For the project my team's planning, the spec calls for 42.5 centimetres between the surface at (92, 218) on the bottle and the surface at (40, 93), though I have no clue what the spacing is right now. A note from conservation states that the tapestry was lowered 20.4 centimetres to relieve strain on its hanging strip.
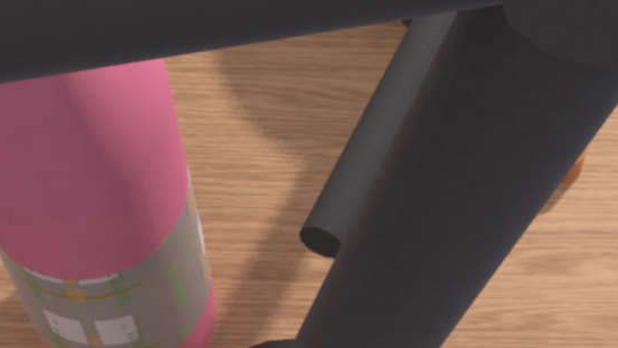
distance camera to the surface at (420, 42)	87.9 centimetres
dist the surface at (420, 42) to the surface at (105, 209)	21.5 centimetres
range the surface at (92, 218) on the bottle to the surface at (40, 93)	6.8 centimetres
